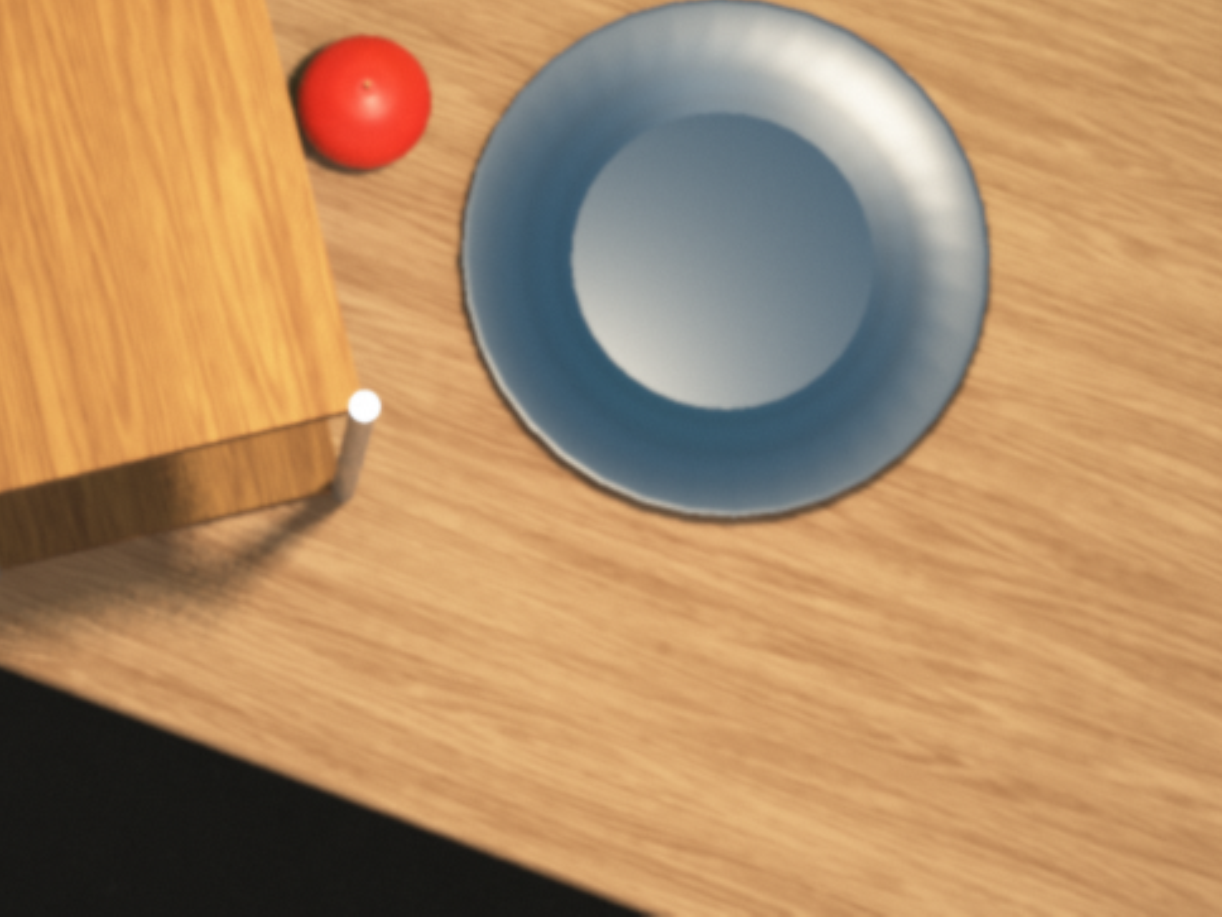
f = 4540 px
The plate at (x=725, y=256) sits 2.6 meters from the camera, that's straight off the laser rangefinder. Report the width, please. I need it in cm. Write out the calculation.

Depth = 260.0 cm (from the question)
Edges: (540, 70), (909, 440)
Size in the image = sqrt((909 - 540)^2 + (440 - 70)^2) = 523 px
Physical size = depth * size in the image / focal length = 260.0 * 523 / 4540 = 30.0 cm
